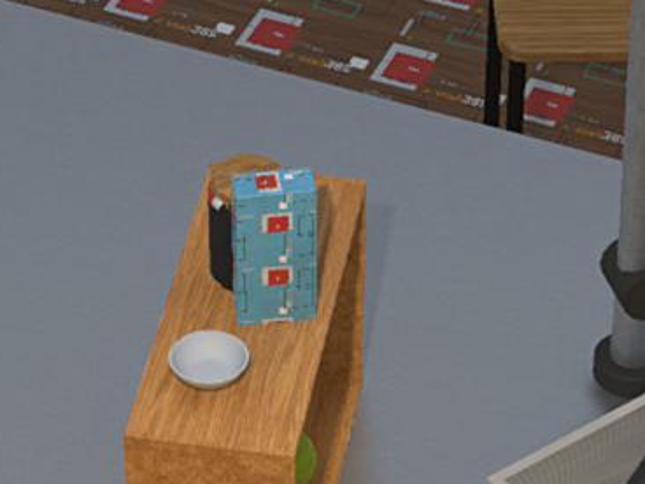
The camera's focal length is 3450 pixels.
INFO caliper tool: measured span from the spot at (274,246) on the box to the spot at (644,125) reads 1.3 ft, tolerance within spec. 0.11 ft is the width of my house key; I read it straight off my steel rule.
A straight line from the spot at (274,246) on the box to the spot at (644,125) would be 1.3 ft long.
